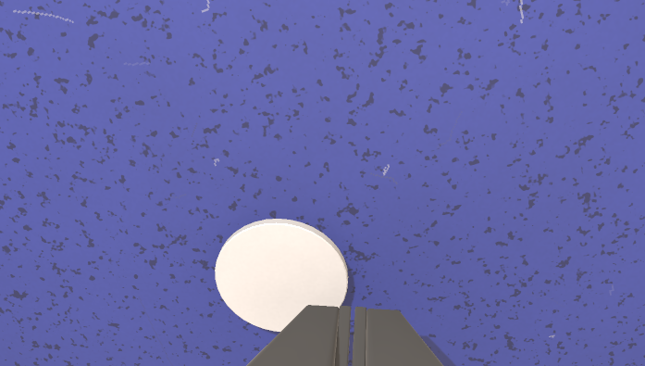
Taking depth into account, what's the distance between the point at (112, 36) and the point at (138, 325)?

60 mm.

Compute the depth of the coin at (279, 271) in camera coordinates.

108 mm.

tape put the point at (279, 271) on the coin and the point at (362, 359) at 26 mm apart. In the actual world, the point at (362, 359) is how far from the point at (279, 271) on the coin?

26 mm.

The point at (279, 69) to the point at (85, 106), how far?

35 mm.

